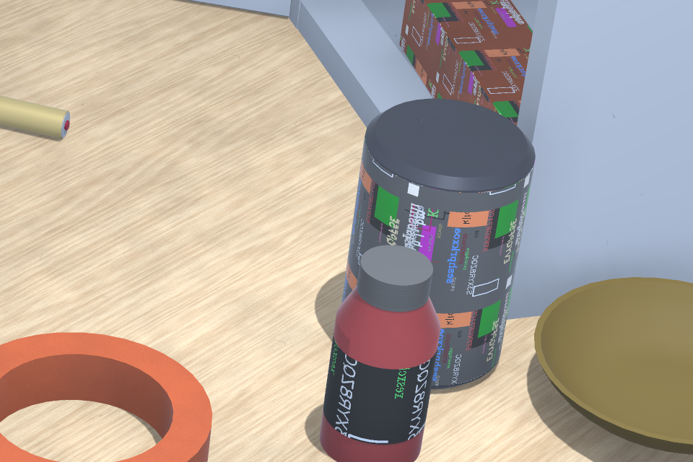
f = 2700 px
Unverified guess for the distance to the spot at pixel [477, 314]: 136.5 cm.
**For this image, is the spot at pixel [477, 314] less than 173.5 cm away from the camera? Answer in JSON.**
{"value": true}

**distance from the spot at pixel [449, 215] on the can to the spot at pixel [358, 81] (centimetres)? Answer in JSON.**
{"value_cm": 25.9}

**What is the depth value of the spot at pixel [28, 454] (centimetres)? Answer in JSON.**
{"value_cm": 108.1}

